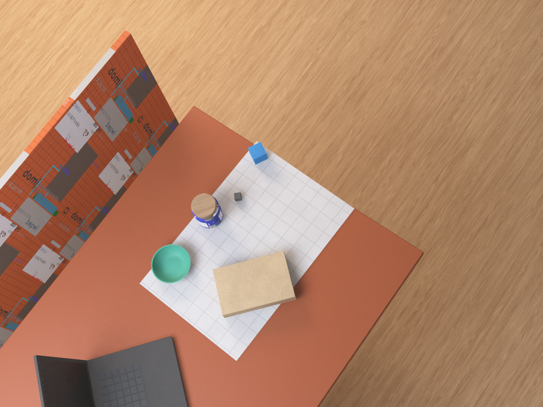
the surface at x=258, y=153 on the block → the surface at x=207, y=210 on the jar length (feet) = 0.8
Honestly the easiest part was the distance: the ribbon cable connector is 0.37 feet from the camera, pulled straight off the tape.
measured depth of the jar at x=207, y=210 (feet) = 6.7
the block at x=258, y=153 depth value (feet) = 7.1
